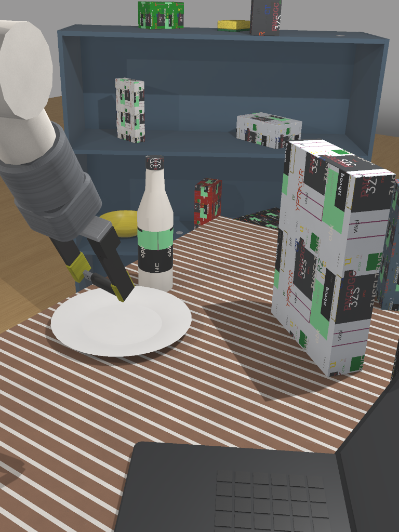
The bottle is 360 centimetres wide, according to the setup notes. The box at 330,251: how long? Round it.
31 centimetres
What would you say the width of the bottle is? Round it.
It looks closer to 6 centimetres, so I'd double-check that 360 centimetres.
